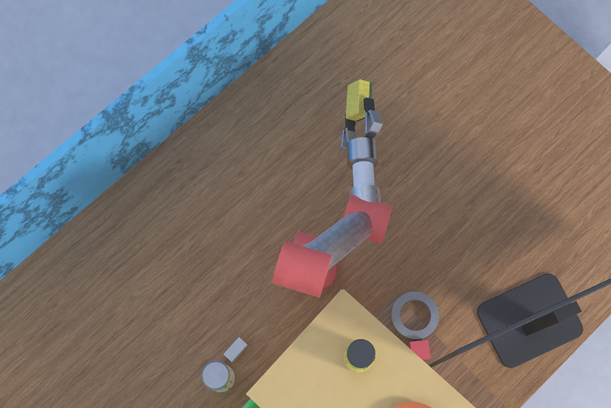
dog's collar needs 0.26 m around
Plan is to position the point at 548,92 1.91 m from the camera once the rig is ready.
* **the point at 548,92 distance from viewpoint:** 2.13 m
